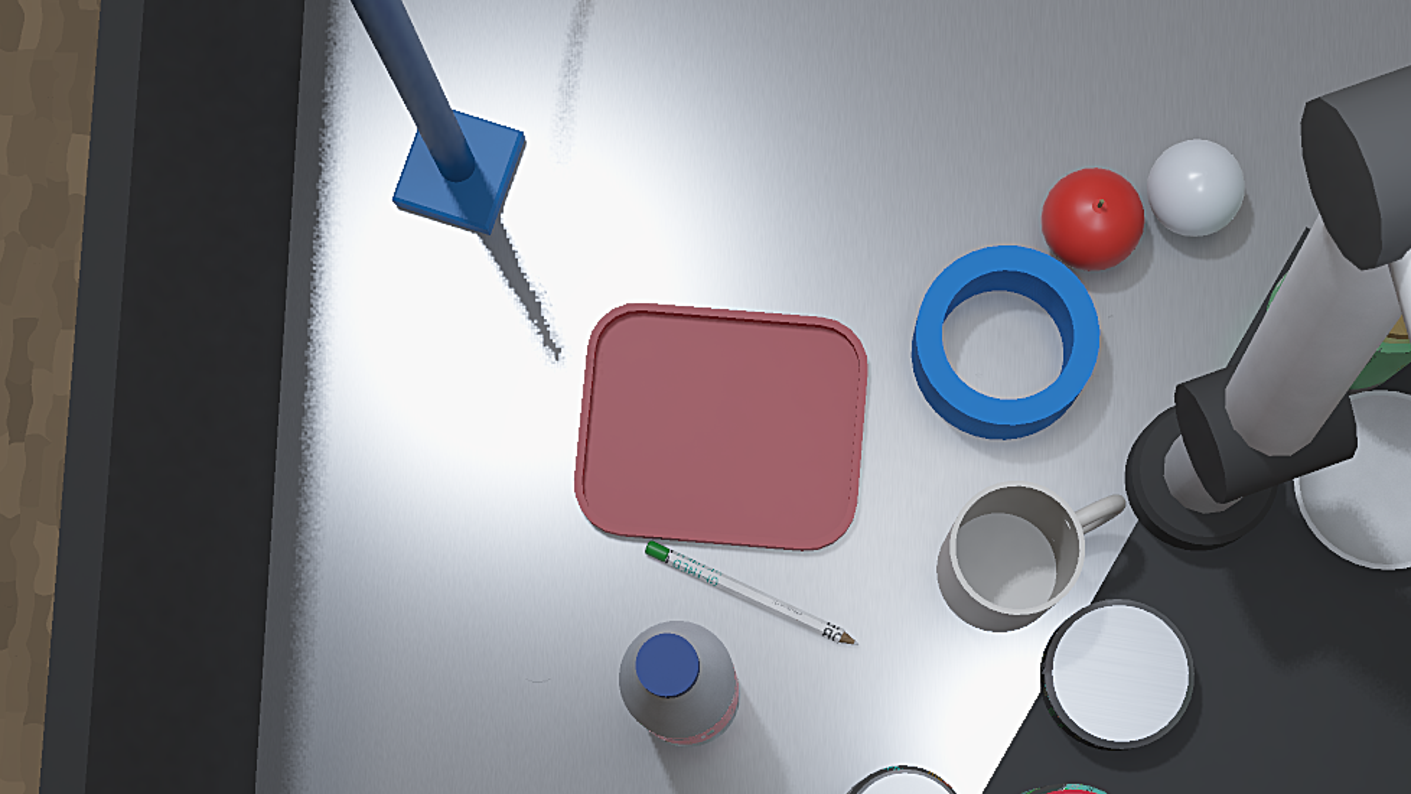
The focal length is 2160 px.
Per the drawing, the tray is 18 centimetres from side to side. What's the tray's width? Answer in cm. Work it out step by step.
Physical span = 18.0 cm, as given
So the width is 18.0 cm.
